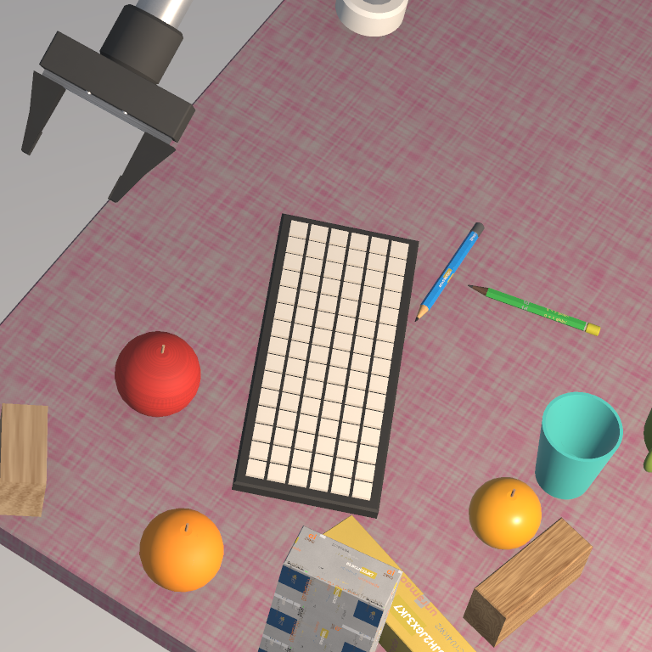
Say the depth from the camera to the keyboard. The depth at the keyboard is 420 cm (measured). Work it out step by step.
Distance from the camera ≈ 420.0 cm (as stated)
Answer: 420.0 cm
